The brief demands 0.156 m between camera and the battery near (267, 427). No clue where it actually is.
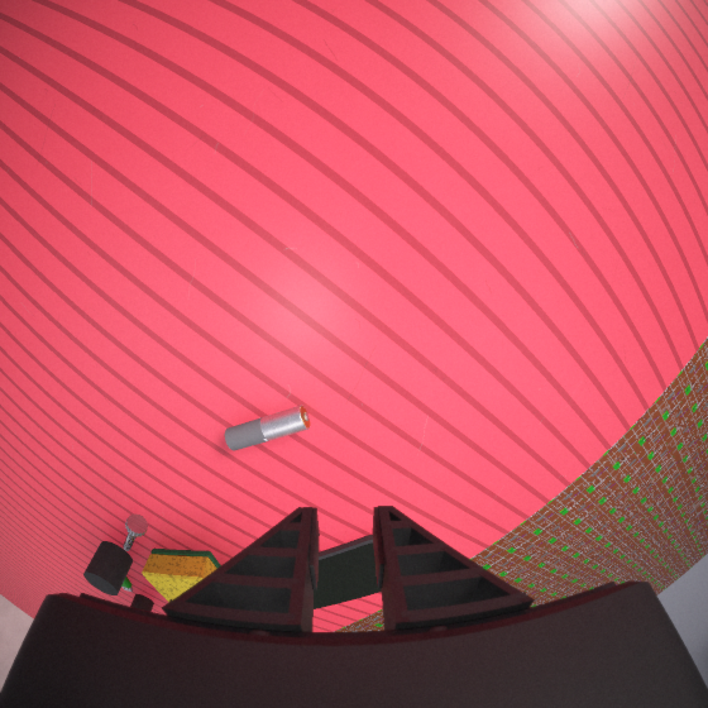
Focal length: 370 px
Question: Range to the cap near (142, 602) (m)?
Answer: 0.309 m

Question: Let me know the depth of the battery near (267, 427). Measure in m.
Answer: 0.197 m

